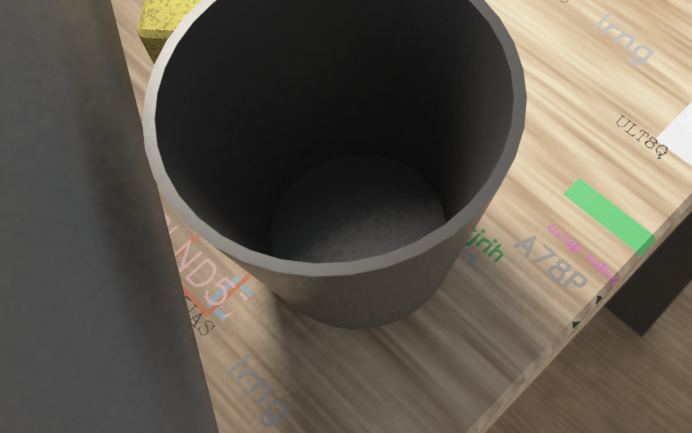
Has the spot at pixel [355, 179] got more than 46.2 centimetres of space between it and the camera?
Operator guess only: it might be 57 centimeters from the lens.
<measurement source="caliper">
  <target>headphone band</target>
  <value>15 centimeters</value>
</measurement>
No.

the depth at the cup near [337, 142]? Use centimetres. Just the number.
27.2

